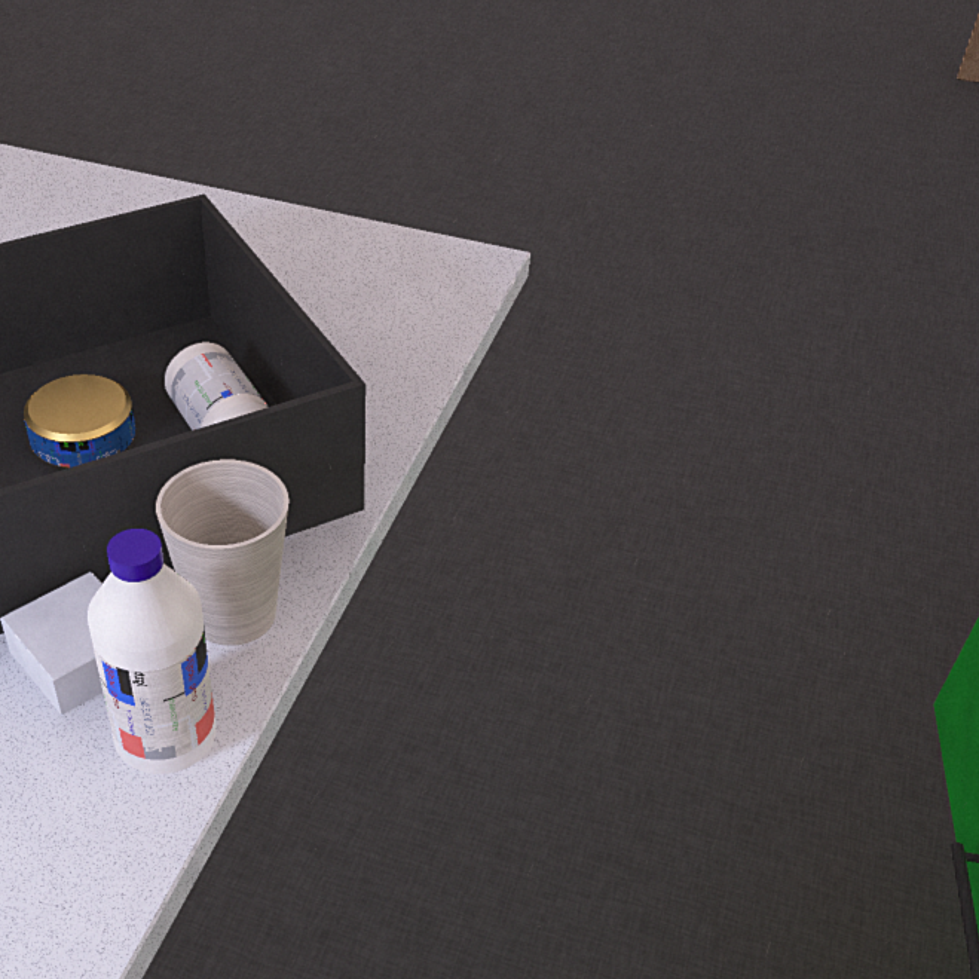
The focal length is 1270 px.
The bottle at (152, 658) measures 6.3 cm across.
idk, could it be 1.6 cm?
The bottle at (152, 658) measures 6.3 cm across.
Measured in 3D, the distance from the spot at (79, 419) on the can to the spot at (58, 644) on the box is 23.4 cm.
